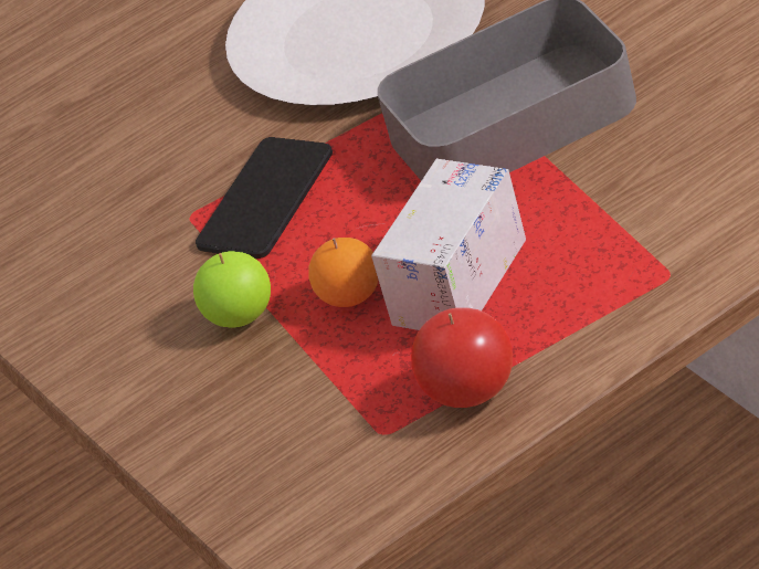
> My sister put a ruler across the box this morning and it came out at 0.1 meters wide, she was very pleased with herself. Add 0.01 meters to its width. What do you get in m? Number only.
0.11
